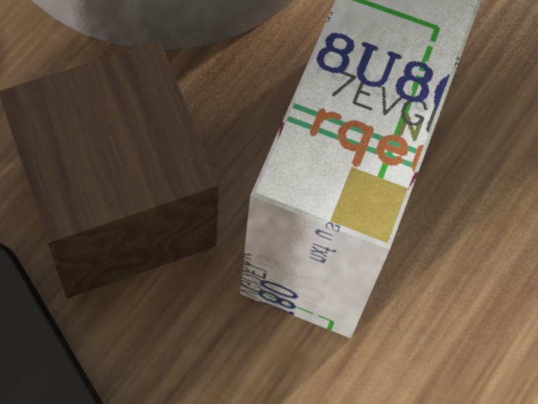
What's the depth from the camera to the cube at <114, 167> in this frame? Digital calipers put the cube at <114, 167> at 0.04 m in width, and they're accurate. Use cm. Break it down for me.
Physical size = 4.0 cm (your figure)
Edges: (32, 194), (199, 139)
Apparent size = √((199 - 32)² + (194 - 139)²) = 176 px
Focal length ≈ 1140 px
Depth = focal length × physical size / apparent size = 1140 × 4.0 / 176 = 25.9 cm
